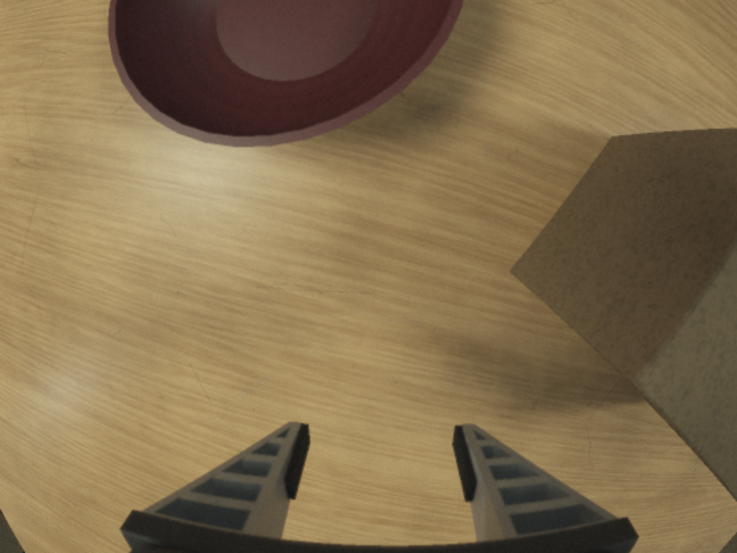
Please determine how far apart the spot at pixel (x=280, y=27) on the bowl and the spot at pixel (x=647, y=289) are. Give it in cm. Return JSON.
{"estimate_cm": 14.2}
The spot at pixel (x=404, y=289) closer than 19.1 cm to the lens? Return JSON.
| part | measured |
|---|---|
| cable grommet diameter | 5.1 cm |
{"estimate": true}
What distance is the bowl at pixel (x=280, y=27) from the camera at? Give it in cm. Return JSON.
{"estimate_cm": 12}
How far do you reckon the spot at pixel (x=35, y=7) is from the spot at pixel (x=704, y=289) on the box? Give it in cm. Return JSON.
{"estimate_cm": 29}
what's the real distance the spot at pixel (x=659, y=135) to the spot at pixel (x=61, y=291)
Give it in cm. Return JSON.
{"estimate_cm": 26.4}
